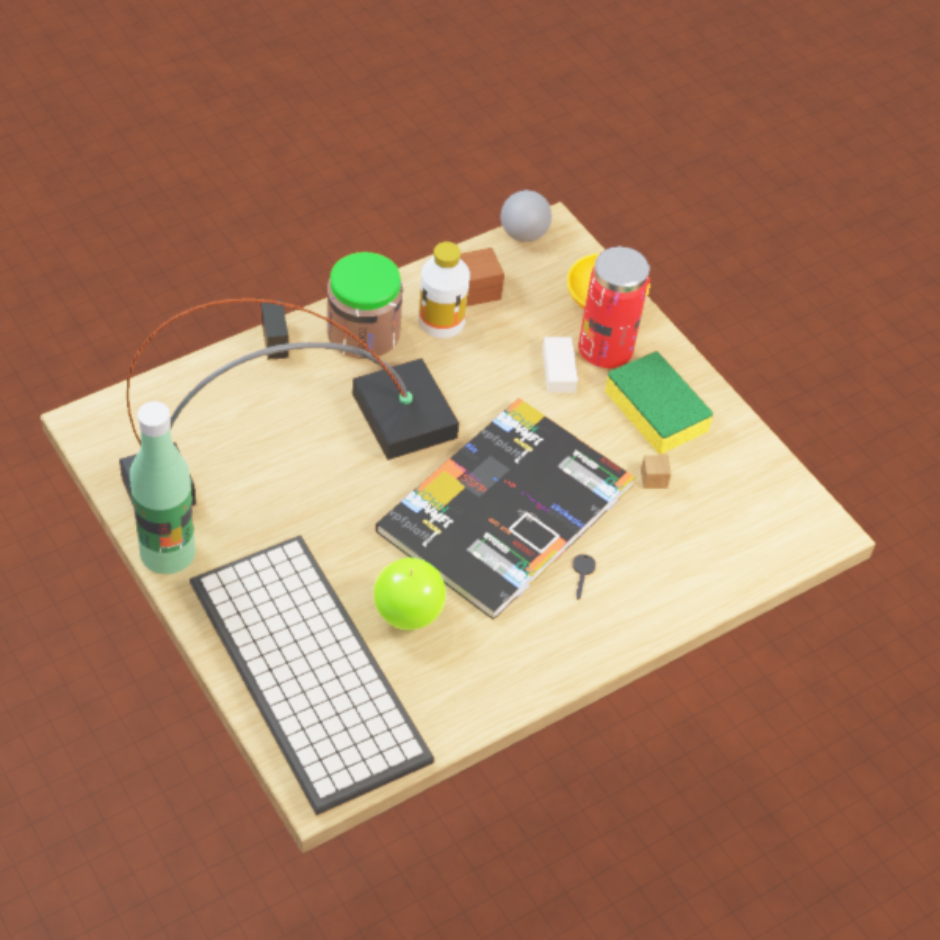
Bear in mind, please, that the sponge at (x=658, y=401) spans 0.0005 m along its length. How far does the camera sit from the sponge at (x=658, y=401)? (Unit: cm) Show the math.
0.0005 m can't be right, so I'll go by the picture.
True span ~ 11.6 cm
Edge pixels: (626, 364), (692, 440)
Span in pixels = sqrt((692 - 626)**2 + (440 - 364)**2) = 101 px
Focal length ~ 1810 px
Distance from the camera = focal length * true span / span in pixels = 1810 * 11.6 / 101 = 207.9 cm
